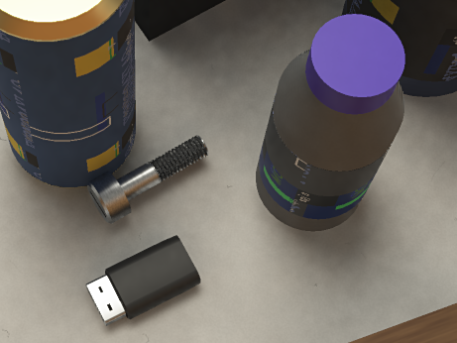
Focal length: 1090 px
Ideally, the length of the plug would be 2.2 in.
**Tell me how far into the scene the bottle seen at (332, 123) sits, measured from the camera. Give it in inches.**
~14.1 in.

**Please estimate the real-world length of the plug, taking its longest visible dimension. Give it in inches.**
~1.6 in.

